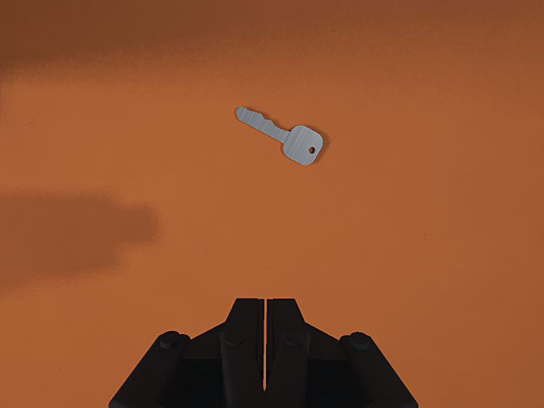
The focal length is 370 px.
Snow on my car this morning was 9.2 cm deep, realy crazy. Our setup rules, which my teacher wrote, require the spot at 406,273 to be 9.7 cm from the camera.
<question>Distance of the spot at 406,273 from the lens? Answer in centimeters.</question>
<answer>24.8</answer>
